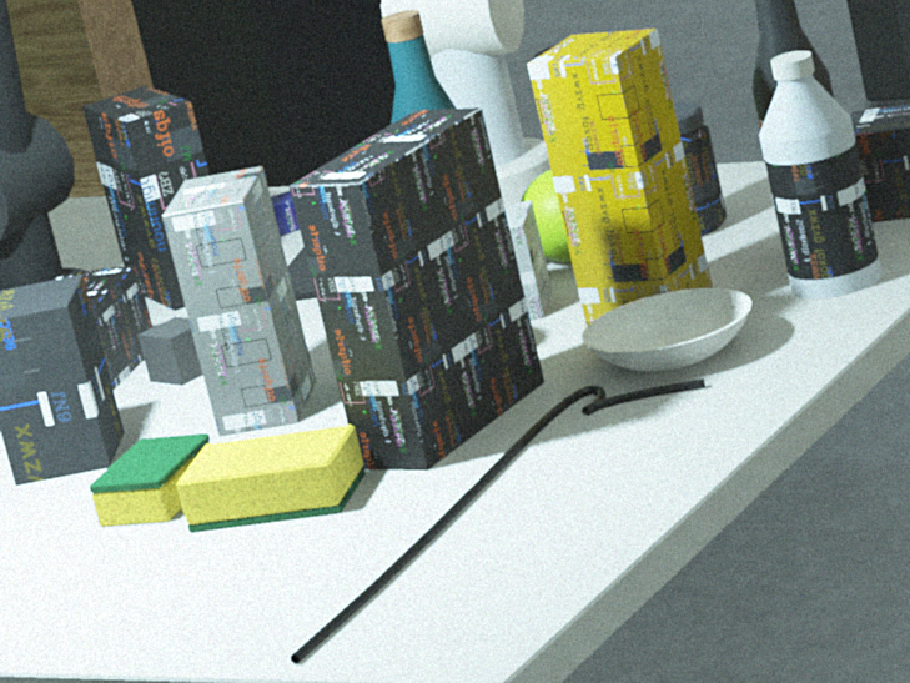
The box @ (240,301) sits 8.9 feet from the camera.
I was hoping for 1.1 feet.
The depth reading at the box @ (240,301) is 8.9 feet.
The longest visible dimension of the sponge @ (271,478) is 0.4 feet.
